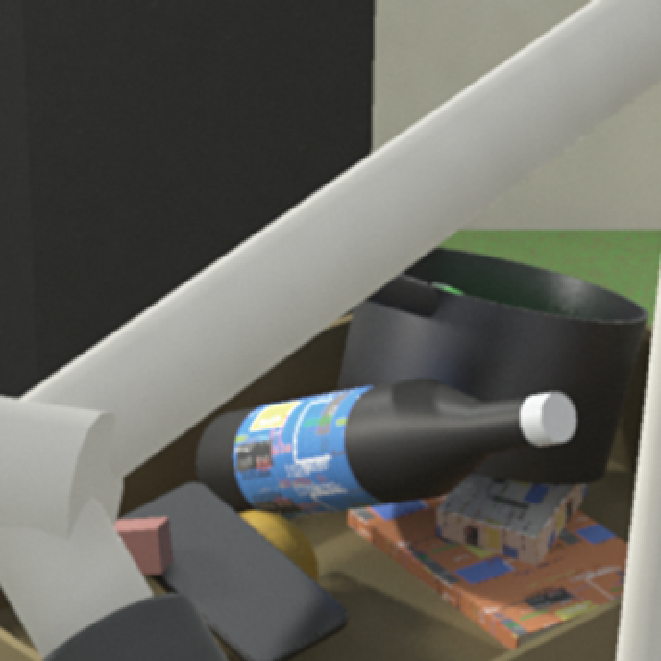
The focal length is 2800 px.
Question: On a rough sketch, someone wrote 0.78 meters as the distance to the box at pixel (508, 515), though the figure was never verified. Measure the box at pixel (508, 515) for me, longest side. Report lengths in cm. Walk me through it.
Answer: Depth ≈ 191.3 cm
Endpoints: (436, 512), (563, 524)
Size in the image = √((563 − 436)² + (524 − 512)²) = 128 px
Physical size = depth × size in the image ÷ focal length = 191.3 × 128 ÷ 2800 = 8.7 cm
